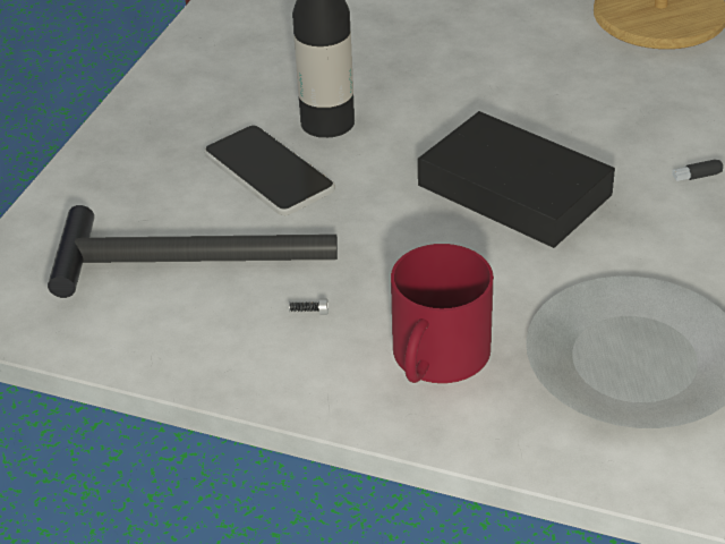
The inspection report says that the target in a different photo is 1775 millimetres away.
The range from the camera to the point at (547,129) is 1528 millimetres.
